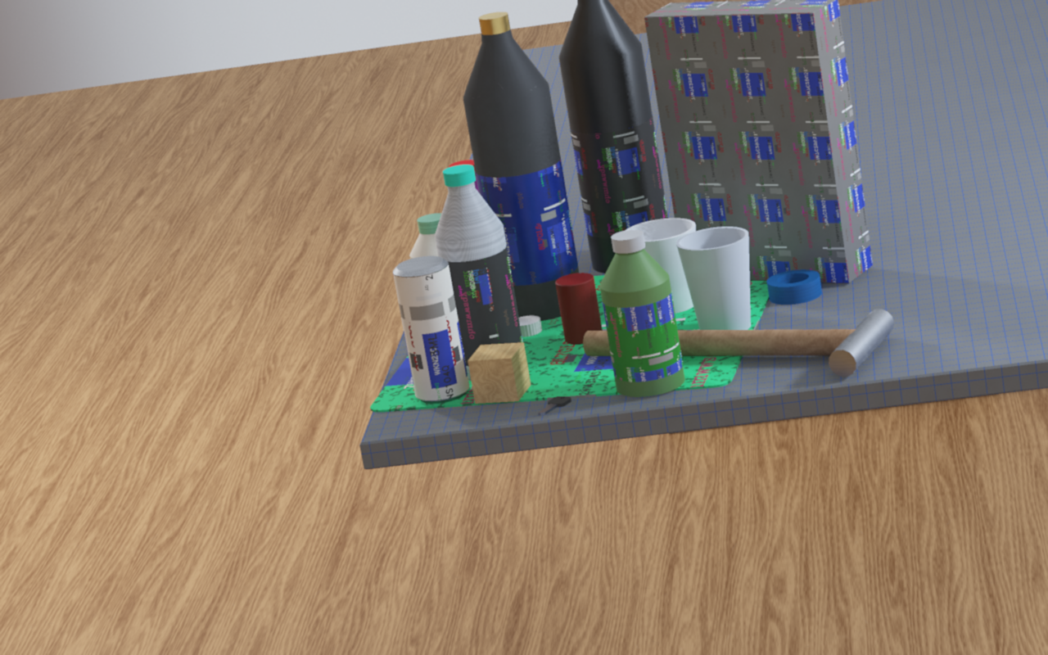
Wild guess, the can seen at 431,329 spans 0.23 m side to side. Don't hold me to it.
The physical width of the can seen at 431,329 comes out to 0.05 m.
